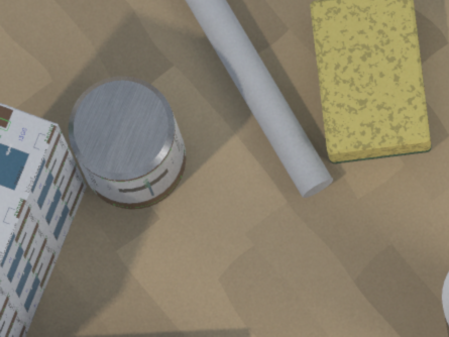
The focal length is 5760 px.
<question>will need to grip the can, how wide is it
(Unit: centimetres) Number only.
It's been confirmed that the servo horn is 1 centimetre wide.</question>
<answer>7</answer>
